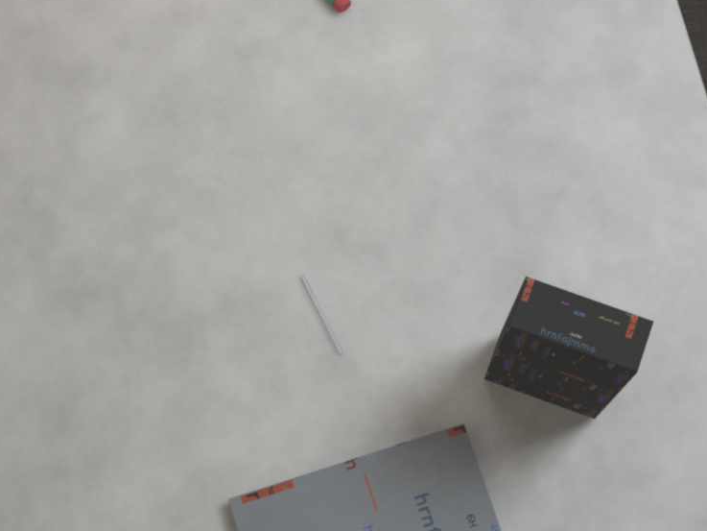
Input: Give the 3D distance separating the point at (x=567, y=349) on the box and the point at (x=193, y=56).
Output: approx. 0.455 meters
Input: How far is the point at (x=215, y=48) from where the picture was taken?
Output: approx. 1.344 meters
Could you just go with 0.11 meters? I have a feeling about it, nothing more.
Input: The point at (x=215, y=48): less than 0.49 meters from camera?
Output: no
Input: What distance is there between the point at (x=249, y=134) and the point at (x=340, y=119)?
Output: approx. 0.079 meters
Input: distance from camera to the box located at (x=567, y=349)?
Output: approx. 1.089 meters
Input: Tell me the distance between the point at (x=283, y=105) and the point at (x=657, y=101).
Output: approx. 0.324 meters
